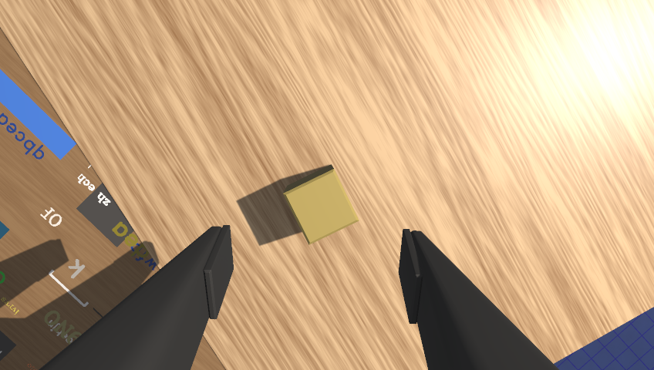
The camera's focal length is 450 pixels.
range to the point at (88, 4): 261mm.
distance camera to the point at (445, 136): 275mm.
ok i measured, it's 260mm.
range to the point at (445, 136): 260mm.
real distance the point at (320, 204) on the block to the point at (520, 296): 143mm.
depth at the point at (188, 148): 256mm.
